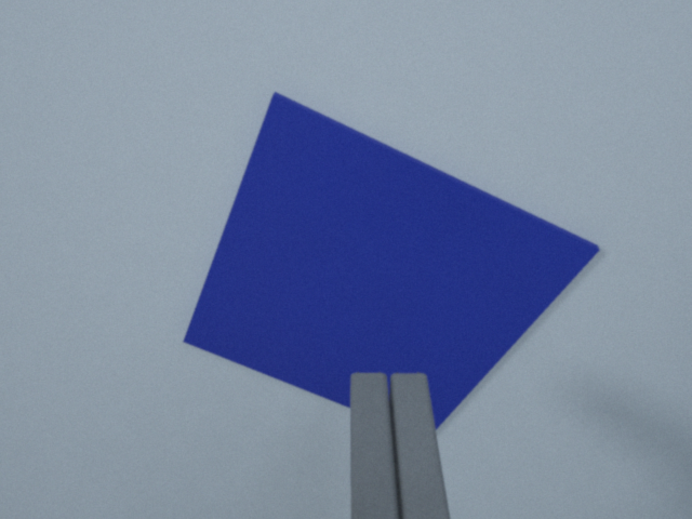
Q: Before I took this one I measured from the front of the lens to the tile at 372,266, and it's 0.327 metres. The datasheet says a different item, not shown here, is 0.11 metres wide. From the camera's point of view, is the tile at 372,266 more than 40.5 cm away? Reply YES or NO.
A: NO
